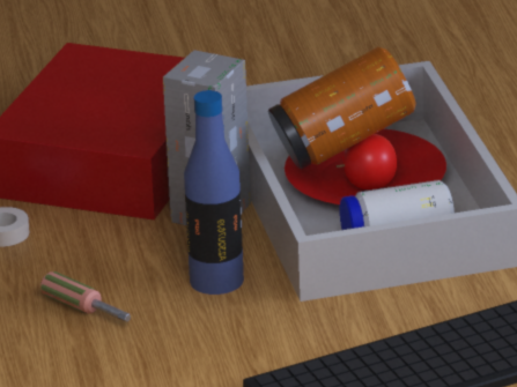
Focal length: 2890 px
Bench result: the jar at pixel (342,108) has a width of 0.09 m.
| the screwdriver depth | 3.33 m |
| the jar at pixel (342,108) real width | 0.09 m |
